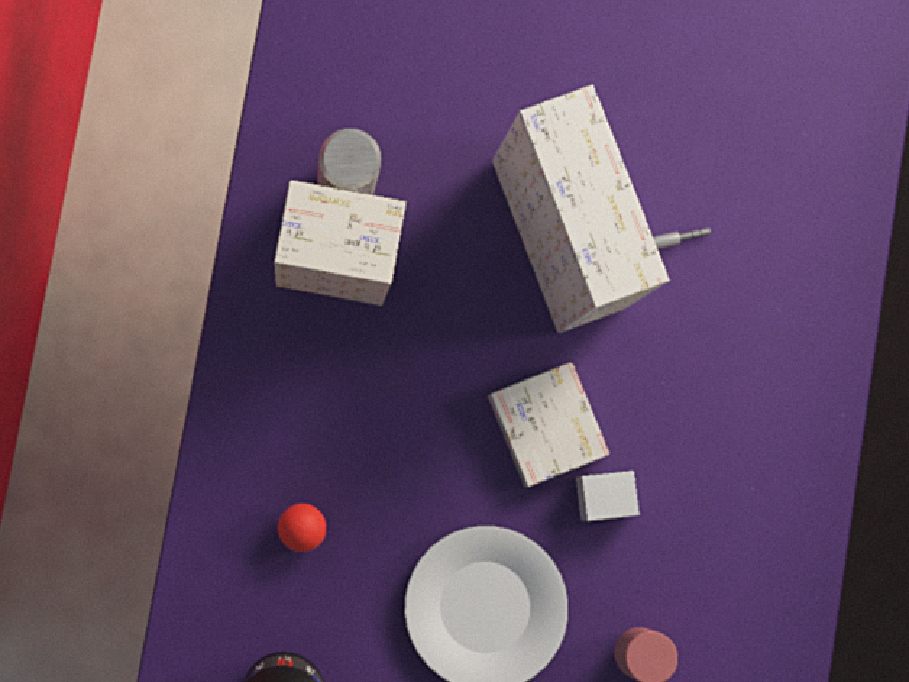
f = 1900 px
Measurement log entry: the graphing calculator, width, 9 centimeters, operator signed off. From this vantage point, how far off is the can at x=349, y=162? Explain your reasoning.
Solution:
Real span ≈ 5.1 cm
Endpoints: (321, 154), (379, 165)
Span in pixels = √((379 - 321)² + (165 - 154)²) = 59 px
Depth = focal length × real span / span in pixels = 1900 × 5.1 / 59 = 164.2 cm
